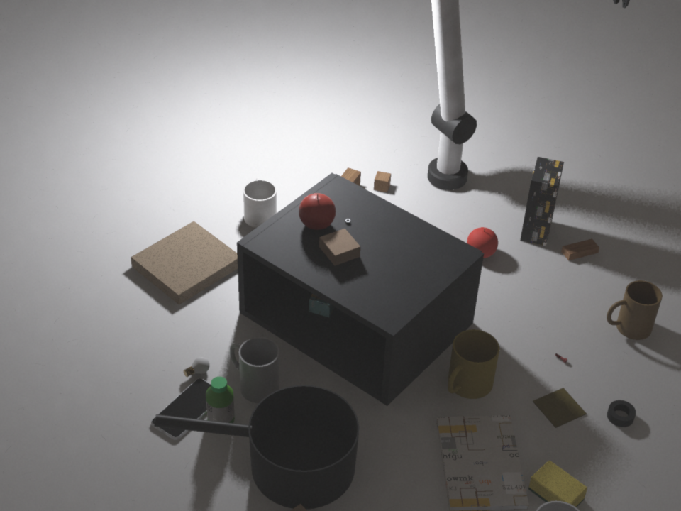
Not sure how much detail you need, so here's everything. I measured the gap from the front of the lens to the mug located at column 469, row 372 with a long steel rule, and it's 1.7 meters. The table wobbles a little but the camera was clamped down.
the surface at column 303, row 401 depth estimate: 1.7 meters.
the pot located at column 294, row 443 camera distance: 1.7 meters.
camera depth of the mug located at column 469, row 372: 1.7 meters.
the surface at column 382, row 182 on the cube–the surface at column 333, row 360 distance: 0.4 meters.
